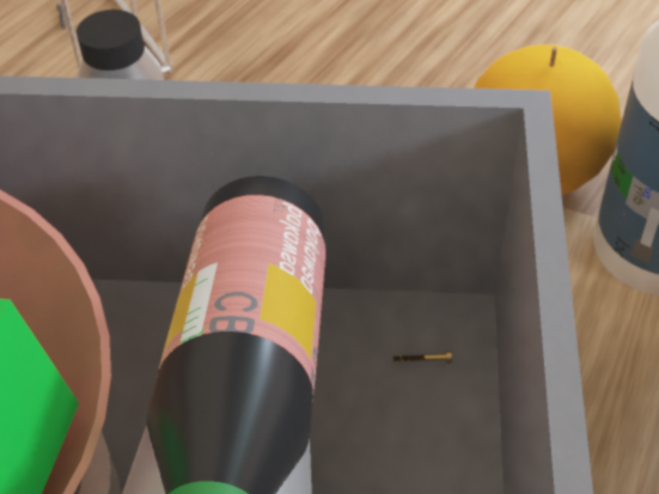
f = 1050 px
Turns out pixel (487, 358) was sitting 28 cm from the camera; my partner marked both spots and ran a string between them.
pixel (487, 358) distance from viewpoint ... 28 cm
